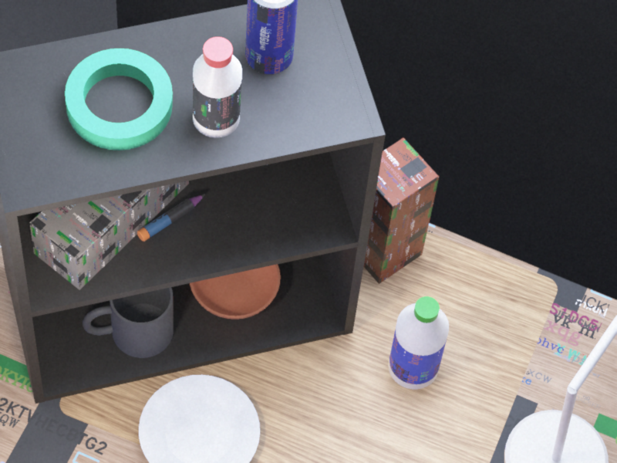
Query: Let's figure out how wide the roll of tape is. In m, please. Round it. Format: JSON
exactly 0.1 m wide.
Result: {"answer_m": 0.1}
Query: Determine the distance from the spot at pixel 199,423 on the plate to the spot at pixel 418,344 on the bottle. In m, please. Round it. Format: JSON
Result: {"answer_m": 0.3}
